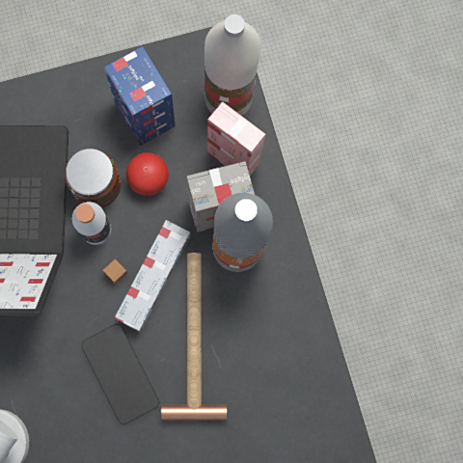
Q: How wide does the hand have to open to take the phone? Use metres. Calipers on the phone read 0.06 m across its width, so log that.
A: 0.06 m
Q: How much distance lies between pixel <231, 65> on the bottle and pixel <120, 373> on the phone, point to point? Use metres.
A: Approximately 0.44 m
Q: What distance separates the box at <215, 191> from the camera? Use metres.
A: Approximately 1.05 m
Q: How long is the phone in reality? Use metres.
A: Approximately 0.13 m
